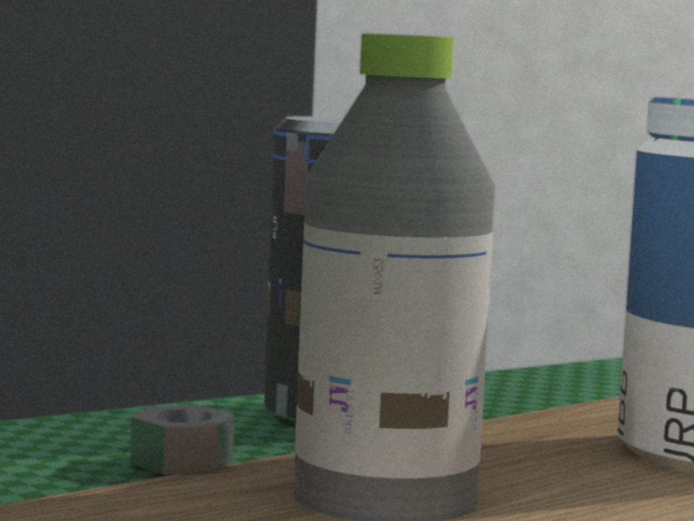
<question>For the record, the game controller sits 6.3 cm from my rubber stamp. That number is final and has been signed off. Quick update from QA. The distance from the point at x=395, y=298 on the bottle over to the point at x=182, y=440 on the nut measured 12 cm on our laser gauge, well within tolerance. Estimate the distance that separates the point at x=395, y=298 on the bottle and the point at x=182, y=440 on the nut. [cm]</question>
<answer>It comes to 12 centimeters.</answer>
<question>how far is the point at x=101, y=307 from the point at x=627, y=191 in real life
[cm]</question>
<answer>Straight line: 285.6 centimeters.</answer>
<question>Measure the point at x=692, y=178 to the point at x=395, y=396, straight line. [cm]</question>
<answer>I get 17.1 centimeters.</answer>
